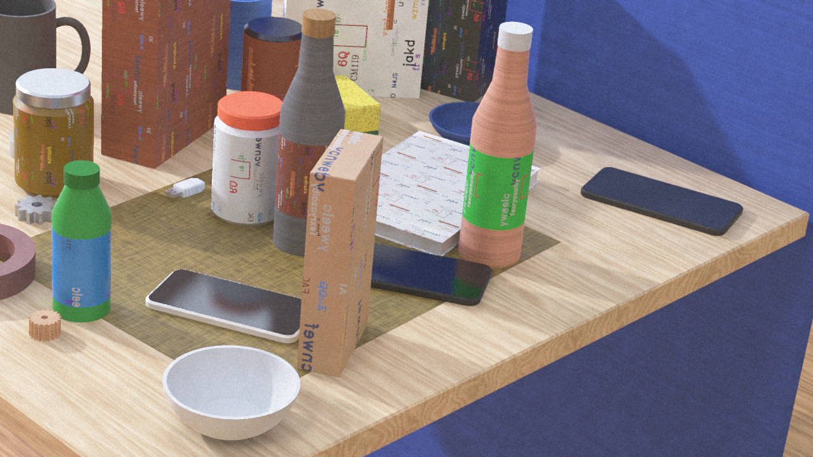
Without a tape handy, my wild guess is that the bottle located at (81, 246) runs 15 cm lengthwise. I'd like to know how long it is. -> ~14 cm.
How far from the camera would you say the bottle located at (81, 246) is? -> ~149 cm.
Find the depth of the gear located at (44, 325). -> ~148 cm.
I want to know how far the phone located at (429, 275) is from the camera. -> ~164 cm.
